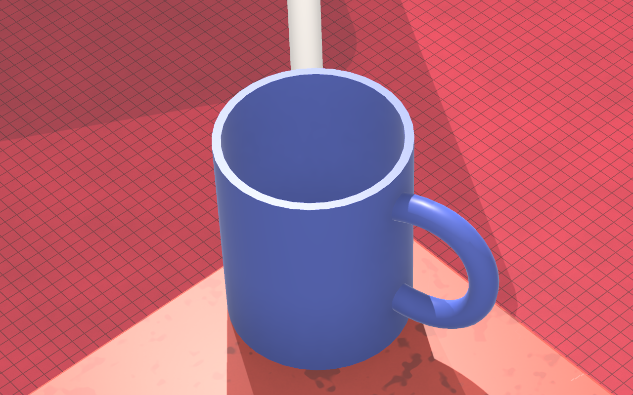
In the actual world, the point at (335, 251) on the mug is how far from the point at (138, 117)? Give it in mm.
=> 1270 millimetres
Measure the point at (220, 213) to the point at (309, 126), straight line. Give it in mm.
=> 50 millimetres
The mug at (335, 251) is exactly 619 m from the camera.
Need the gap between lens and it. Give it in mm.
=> 619 m can't be right. It looks like about 619 millimetres.
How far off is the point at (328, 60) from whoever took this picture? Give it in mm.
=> 1922 millimetres
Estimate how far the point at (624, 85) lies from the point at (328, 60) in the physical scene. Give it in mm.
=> 295 millimetres
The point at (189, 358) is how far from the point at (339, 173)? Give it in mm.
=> 84 millimetres
